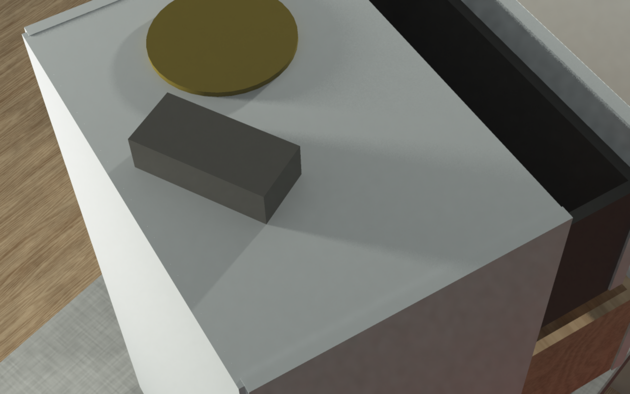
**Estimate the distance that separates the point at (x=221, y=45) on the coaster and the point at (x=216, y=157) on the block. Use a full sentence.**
As the crow flies, the point at (x=221, y=45) on the coaster to the point at (x=216, y=157) on the block is 4.5 in.

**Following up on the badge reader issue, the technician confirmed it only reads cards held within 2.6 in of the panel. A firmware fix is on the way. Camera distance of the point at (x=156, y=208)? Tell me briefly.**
The depth of the point at (x=156, y=208) is 23.7 in.

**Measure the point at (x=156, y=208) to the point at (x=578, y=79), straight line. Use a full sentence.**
Measured point to point, the point at (x=156, y=208) and the point at (x=578, y=79) are 11.1 in apart.

